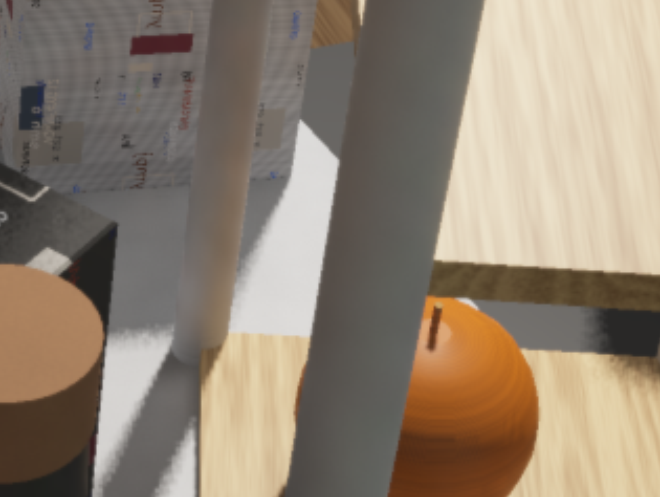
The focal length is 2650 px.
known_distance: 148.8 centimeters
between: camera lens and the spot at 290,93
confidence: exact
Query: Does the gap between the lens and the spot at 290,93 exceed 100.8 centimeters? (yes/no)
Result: Yes
